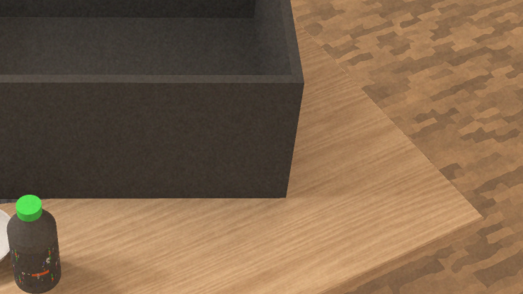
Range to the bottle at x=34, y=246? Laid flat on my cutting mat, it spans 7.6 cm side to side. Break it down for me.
True size ≈ 7.6 cm (as stated)
Opposite edges: (9, 247), (57, 241)
Size in pixels = sqrt((57 - 9)^2 + (247 - 241)^2) = 48 px
Focal length ≈ 960 px
Depth = focal length * true size / size in pixels = 960 * 7.6 / 48 = 152.0 cm
